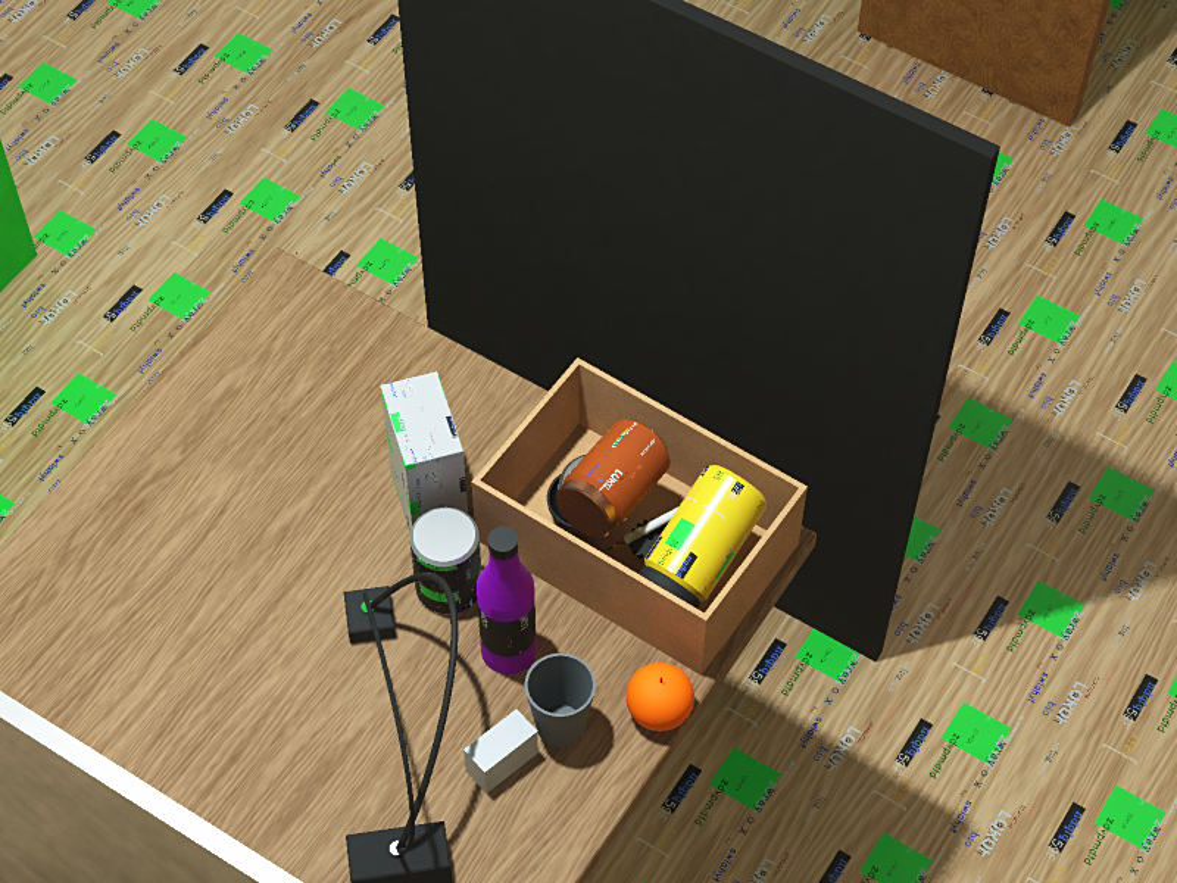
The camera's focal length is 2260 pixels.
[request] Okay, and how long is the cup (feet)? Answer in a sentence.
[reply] I make the cup about 0.3 ft.
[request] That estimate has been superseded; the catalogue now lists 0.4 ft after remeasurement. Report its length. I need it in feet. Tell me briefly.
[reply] 0.4 ft end to end.
